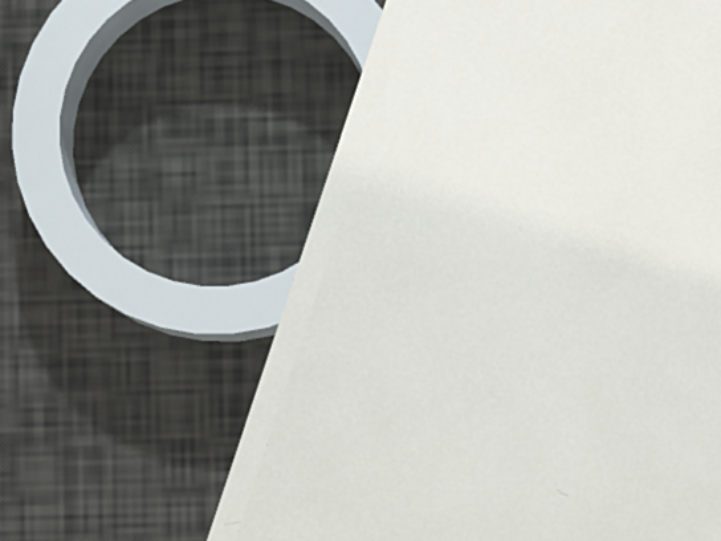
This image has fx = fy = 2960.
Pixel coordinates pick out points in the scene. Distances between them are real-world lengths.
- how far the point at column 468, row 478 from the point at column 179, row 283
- About 27 centimetres
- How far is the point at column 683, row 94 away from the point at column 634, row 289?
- About 3 centimetres
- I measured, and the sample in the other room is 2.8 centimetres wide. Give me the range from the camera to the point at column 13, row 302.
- About 73 centimetres
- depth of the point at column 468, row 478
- About 45 centimetres
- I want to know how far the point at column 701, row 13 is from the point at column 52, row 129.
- About 29 centimetres
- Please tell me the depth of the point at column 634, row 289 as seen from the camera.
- About 45 centimetres
